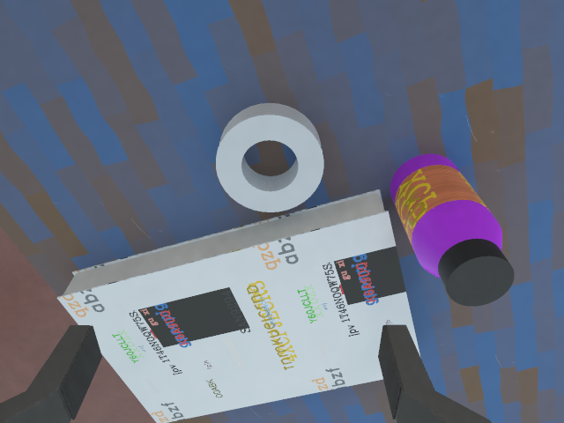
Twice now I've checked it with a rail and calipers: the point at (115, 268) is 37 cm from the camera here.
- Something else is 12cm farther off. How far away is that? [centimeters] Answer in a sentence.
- Going by the figure you gave, it's 49cm.
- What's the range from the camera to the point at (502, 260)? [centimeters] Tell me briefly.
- 23.8cm.
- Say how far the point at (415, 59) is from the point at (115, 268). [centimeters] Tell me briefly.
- 28.2cm
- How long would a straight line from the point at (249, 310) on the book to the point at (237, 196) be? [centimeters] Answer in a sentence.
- I get 10.4cm.
